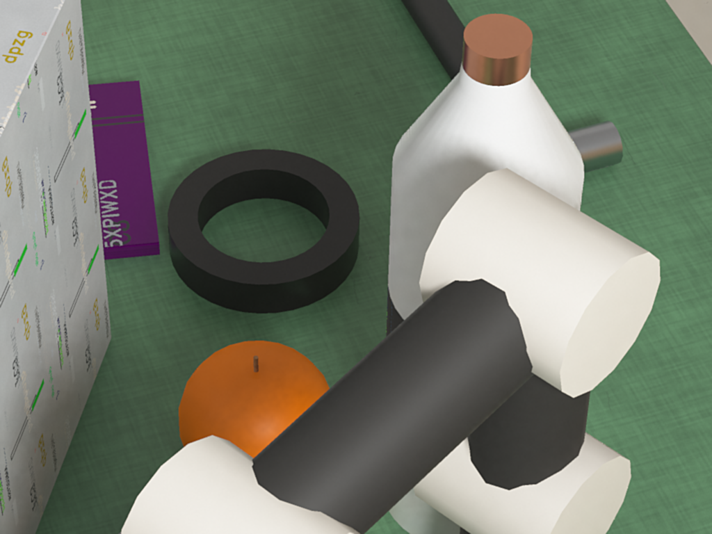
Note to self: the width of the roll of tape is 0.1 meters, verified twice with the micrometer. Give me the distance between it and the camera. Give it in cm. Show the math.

Real size = 10.0 cm (given)
Opposite edges: (168, 231), (359, 231)
Size in the image = 359 - 168 = 191 px
Focal length ≈ 2320 px
Distance from the camera = focal length × real size / size in the image = 2320 × 10.0 / 191 = 121.5 cm
